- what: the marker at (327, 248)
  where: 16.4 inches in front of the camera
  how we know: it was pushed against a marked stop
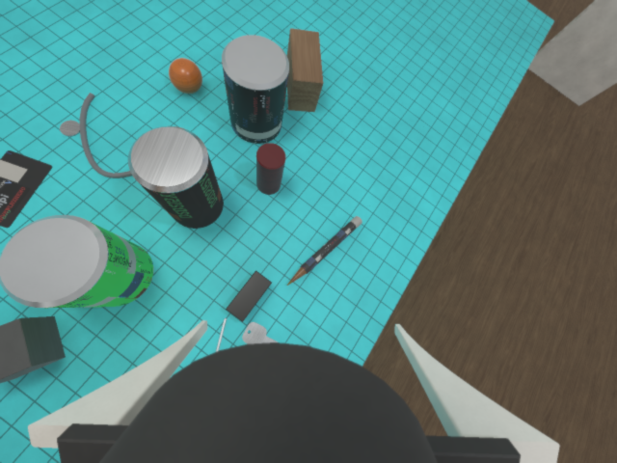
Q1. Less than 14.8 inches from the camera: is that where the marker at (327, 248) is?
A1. nope

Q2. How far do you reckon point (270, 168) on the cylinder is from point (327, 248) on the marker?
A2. roughly 5.9 inches

